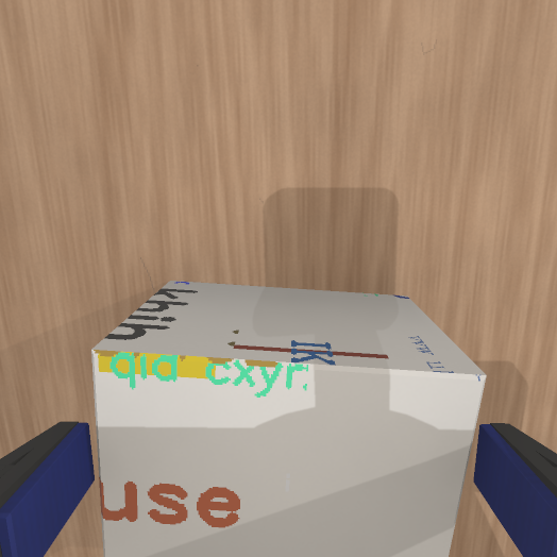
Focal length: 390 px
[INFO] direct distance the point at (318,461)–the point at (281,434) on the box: 0.01 m
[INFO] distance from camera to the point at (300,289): 0.13 m
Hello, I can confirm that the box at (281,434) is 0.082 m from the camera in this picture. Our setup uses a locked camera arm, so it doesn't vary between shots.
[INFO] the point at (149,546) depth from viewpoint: 0.09 m
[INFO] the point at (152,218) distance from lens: 0.128 m
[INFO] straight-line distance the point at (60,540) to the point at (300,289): 0.144 m
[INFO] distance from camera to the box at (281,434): 0.082 m
